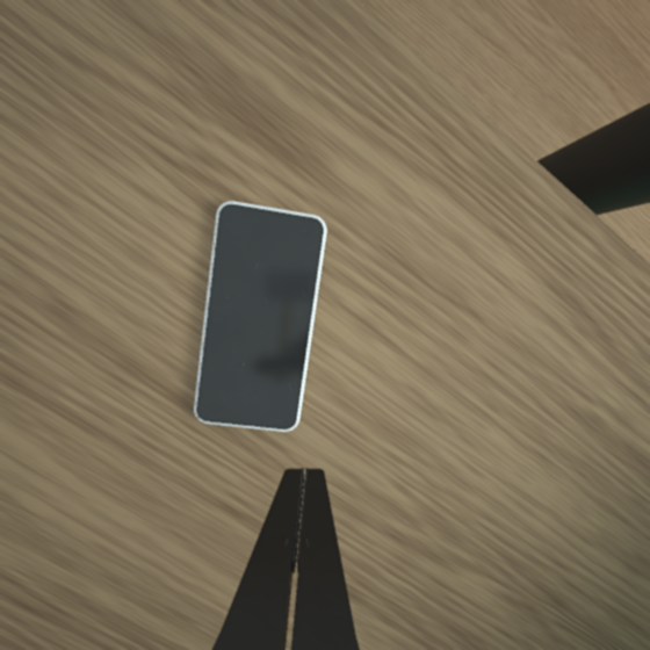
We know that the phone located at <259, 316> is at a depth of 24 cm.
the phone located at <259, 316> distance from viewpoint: 24 cm
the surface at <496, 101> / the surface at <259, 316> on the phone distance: 110.4 cm
